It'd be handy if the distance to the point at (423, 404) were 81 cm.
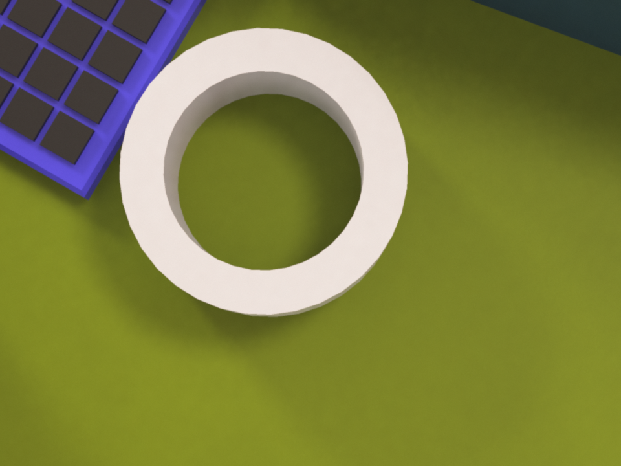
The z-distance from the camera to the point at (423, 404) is 56.1 cm.
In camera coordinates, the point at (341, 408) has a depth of 56.2 cm.
